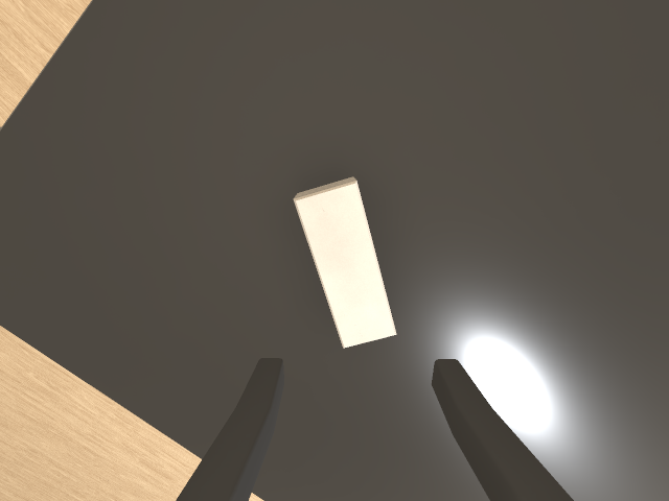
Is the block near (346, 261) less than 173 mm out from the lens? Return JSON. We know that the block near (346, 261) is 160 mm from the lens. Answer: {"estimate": true}
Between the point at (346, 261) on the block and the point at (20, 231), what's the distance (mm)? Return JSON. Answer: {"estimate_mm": 193}
